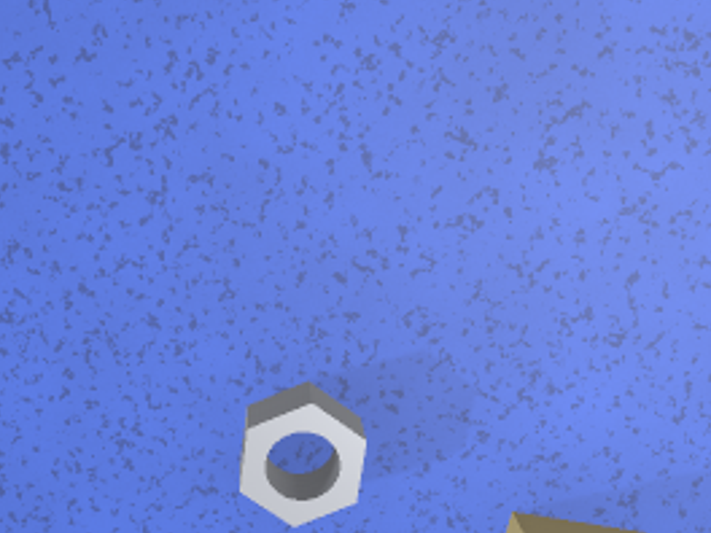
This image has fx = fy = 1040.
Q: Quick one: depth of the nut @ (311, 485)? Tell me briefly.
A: Roughly 284 millimetres from the viewpoint.
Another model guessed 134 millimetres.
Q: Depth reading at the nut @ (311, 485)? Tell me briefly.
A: 284 millimetres.
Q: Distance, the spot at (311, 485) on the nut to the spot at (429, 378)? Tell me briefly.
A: Estimated: 45 millimetres.
